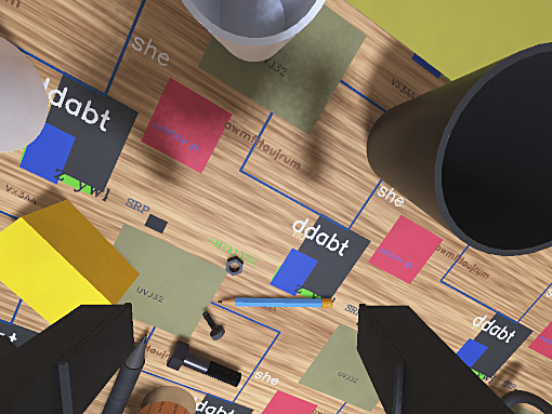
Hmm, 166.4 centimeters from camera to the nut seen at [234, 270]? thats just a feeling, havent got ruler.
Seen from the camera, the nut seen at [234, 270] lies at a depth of 22.2 centimeters.
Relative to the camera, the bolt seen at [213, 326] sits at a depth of 23 centimeters.
